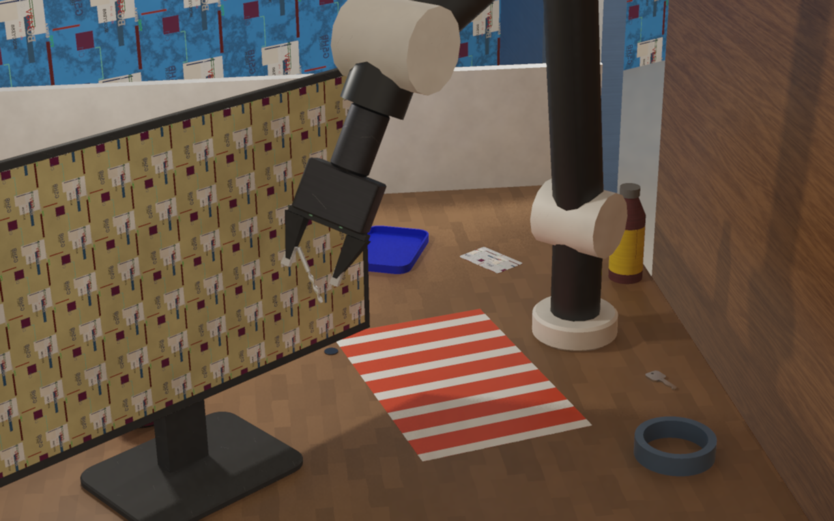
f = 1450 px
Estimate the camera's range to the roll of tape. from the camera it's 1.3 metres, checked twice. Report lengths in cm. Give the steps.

Distance from the camera ≈ 130.0 cm, as given
So the depth is 130.0 cm.
